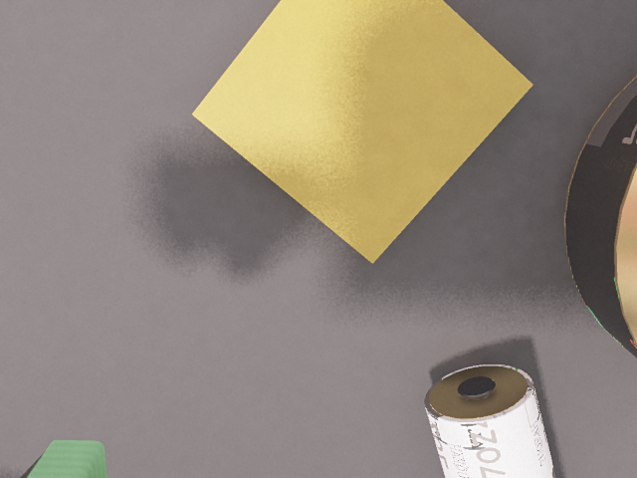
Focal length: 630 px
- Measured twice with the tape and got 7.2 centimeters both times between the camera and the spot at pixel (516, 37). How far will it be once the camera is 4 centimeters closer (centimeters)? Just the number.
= 3.2
